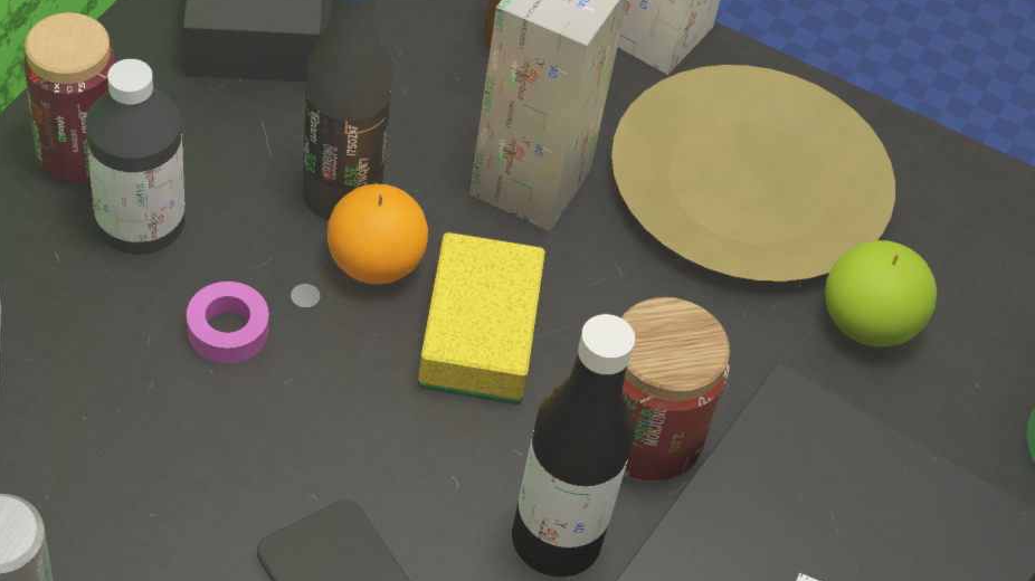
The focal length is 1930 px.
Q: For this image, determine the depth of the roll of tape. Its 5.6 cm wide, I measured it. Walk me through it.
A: True size ≈ 5.6 cm, as given
Opposite edges: (187, 322), (267, 322)
Size in the image = 267 − 187 = 80 px
Distance = focal length × true size ÷ size in the image = 1930 × 5.6 ÷ 80 = 135.1 cm
